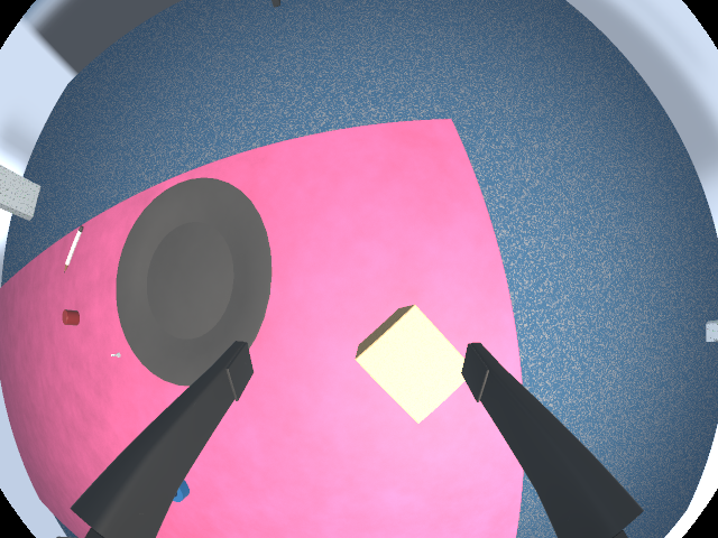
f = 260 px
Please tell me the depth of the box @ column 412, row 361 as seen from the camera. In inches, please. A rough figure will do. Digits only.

7

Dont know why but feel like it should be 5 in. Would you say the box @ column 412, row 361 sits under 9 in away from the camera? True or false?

True.

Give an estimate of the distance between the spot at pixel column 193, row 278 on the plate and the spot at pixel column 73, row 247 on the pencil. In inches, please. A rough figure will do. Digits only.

14

